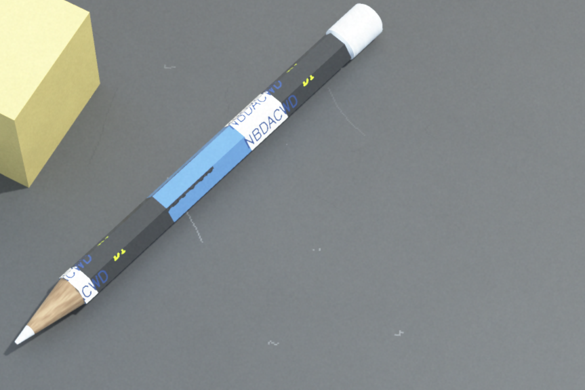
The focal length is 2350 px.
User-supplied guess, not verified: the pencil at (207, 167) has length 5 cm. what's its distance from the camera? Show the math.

Physical size ≈ 13.8 cm
Endpoints: (15, 342), (375, 12)
Size in the image = sqrt((375 - 15)^2 + (342 - 12)^2) = 488 px
Depth = focal length * physical size / size in the image = 2350 * 13.8 / 488 = 66.5 cm
